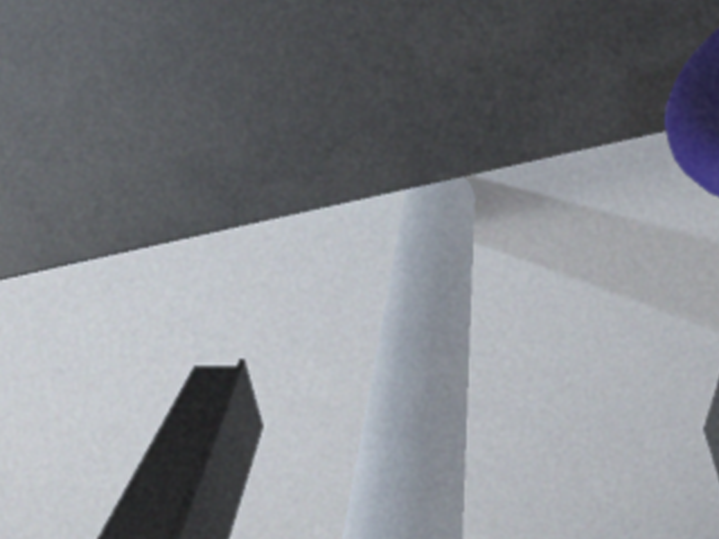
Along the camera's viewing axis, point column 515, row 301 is 0.987 m out.
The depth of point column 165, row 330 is 1.121 m.
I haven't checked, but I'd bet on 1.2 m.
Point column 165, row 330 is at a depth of 1.121 m.
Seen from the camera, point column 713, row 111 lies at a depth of 0.104 m.
